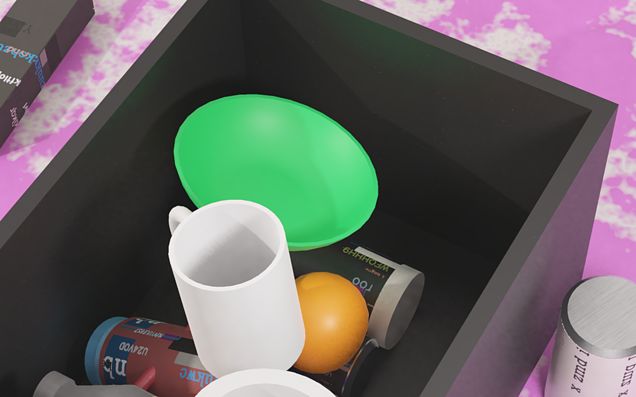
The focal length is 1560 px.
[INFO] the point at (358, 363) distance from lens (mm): 1100
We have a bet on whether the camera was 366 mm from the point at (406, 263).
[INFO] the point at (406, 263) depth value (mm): 1210
